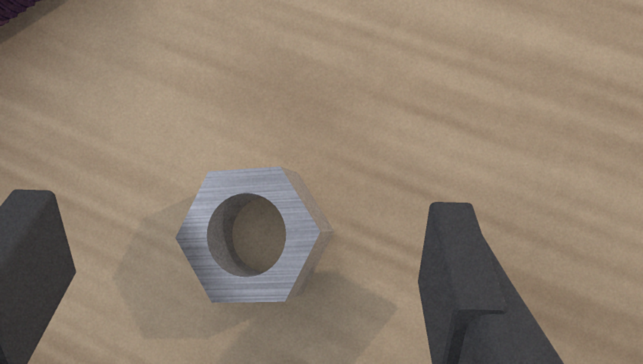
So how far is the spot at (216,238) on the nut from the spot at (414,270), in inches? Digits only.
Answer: 1.6
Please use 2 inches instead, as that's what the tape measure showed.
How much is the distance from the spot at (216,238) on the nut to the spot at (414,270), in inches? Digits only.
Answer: 2
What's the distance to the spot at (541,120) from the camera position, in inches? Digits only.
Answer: 5.7
